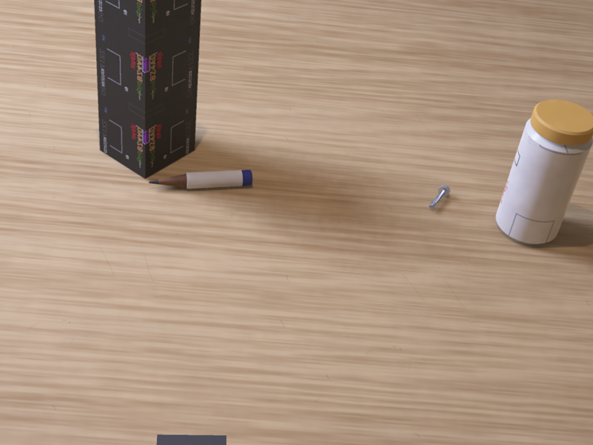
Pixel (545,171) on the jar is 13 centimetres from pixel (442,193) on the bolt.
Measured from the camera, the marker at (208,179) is 92 centimetres away.
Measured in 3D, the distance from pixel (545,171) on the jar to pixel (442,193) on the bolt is 13 centimetres.
